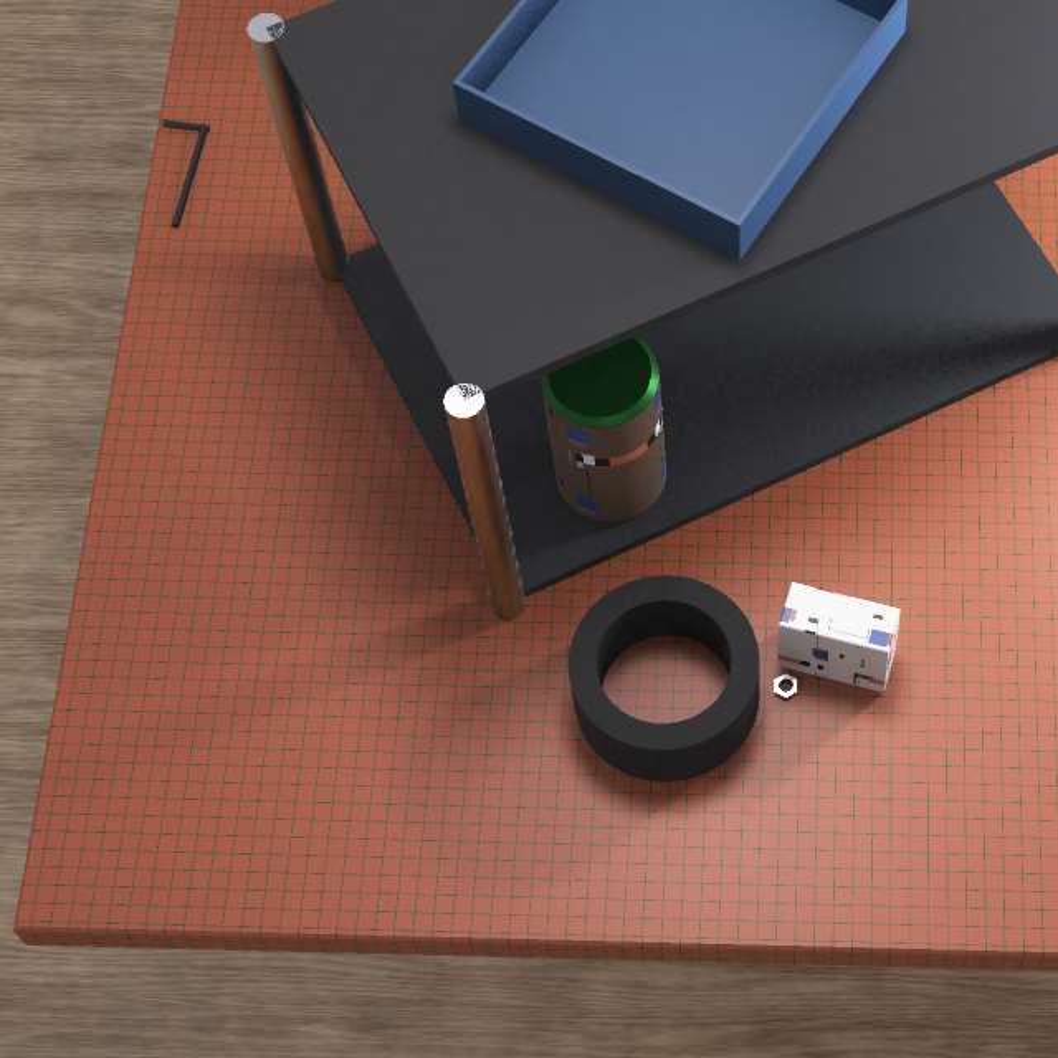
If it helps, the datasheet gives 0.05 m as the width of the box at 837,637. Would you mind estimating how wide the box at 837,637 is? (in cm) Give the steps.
Actual size = 5.0 cm, as given
No estimate is needed, so the answer is 5.0 cm.
